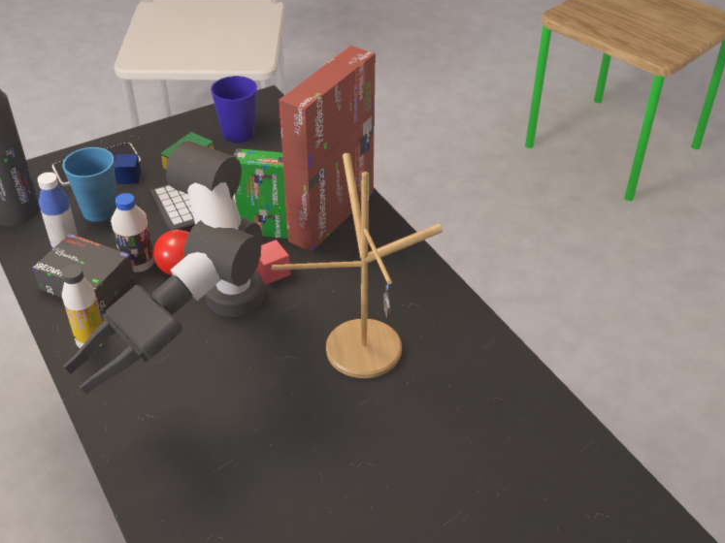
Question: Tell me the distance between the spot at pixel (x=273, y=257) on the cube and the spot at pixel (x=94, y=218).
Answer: It's about 0.37 m.

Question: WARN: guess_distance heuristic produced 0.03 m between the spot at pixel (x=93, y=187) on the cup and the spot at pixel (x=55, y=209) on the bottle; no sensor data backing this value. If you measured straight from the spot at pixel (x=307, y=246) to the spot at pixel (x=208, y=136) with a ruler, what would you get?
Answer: Looks like 0.41 m.

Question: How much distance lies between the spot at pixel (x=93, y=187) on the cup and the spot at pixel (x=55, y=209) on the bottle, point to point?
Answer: Around 0.09 m.

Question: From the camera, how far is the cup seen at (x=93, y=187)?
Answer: Looks like 1.63 m.

